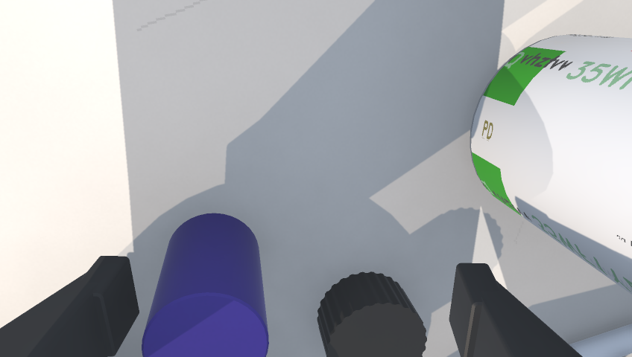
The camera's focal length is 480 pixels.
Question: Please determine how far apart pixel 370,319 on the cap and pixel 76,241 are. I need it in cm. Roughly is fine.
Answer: 9

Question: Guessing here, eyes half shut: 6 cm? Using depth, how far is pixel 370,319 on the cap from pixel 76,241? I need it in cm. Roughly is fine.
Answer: 9

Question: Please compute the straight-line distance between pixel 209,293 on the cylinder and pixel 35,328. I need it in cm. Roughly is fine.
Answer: 3

